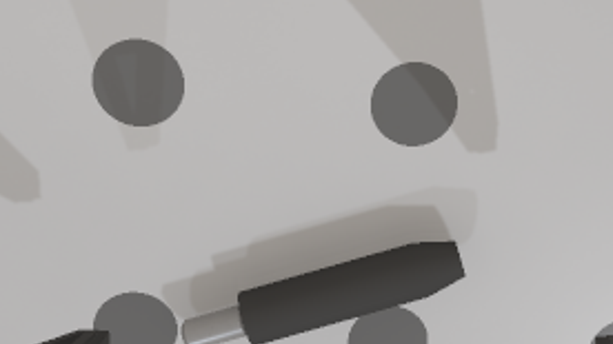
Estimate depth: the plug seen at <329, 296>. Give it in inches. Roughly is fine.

7 in.

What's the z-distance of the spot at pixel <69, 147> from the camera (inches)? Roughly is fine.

7 in.

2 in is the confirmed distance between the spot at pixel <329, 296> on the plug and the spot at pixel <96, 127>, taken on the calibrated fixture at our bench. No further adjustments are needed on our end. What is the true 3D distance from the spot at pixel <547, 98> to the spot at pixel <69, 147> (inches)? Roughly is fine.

3 in.

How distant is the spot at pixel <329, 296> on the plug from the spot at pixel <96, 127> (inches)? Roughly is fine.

2 in.

